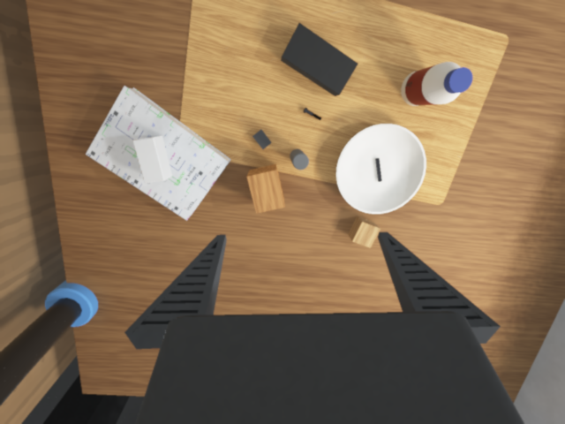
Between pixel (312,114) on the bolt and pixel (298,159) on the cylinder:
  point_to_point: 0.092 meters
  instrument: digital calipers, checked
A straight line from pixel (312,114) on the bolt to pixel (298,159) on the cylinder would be 0.092 meters long.
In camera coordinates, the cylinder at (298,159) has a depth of 0.438 meters.
